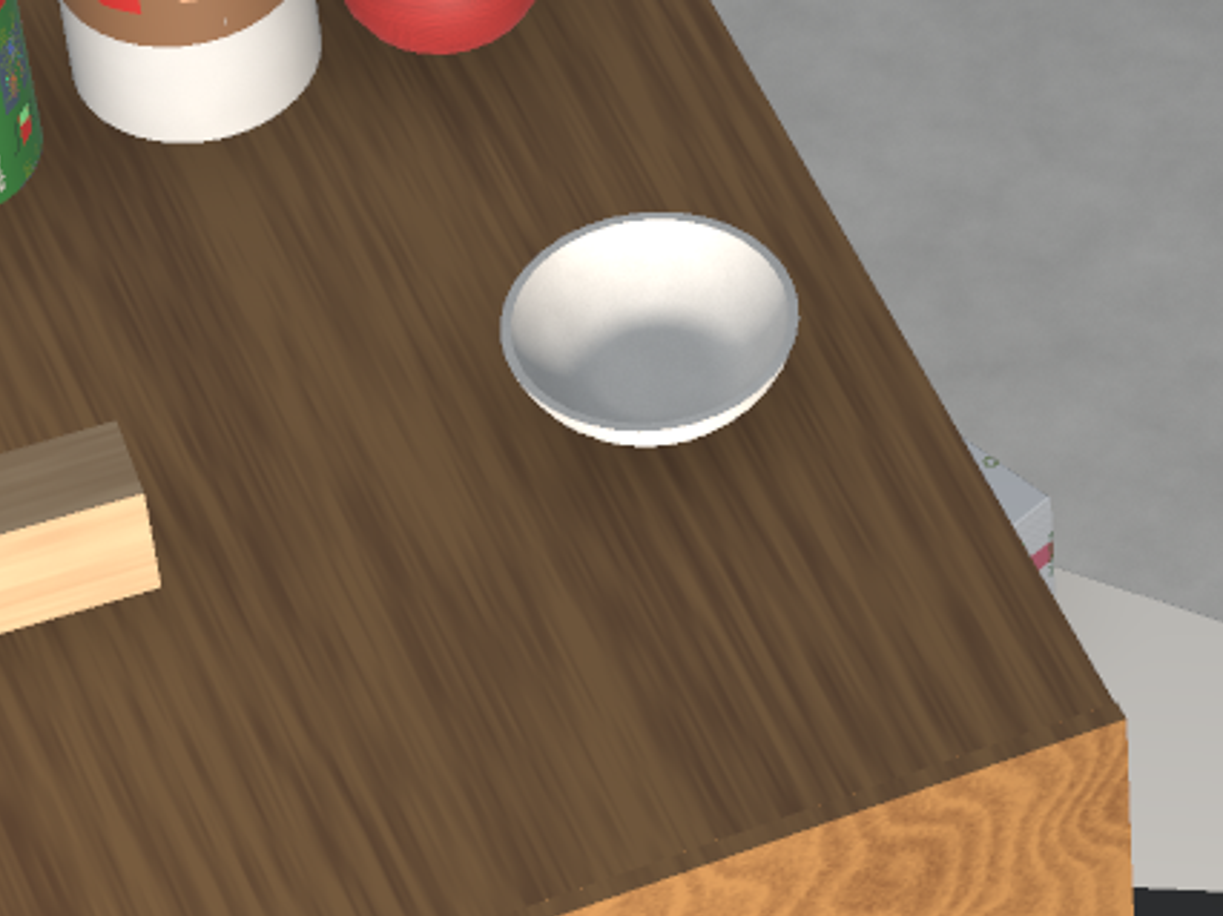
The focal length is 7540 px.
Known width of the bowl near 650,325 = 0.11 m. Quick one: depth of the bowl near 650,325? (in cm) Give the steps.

Physical size ~ 11.0 cm (your figure)
Edges: (500, 328), (796, 328)
Size in the image = 796 - 500 = 296 px
Distance = focal length * physical size / size in the image = 7540 * 11.0 / 296 = 280.2 cm
